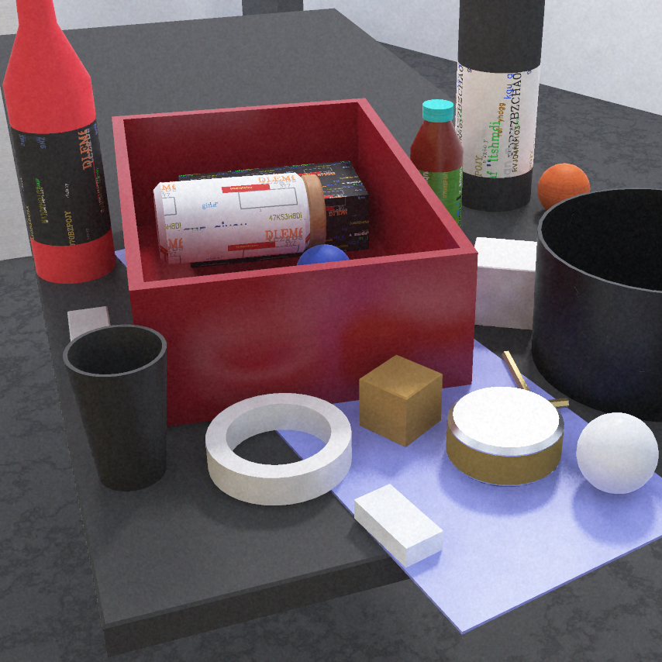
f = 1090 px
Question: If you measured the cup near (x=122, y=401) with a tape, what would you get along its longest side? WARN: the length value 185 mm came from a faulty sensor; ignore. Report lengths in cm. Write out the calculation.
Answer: Depth ≈ 76.4 cm
Endpoints: (114, 325), (114, 489)
Size in pixels = 489 − 325 = 164 px
Actual size = depth × size in pixels / focal length = 76.4 × 164 / 1090 = 11.5 cm
